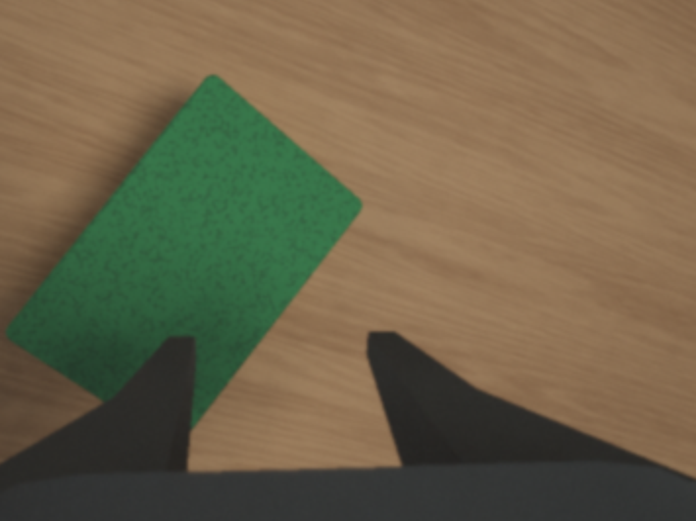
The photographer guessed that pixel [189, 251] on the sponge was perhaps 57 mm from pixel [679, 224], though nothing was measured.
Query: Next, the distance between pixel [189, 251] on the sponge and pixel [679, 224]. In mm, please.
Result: Roughly 231 mm in a straight line.
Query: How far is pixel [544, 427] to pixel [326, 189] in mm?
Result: About 104 mm, straight-line.
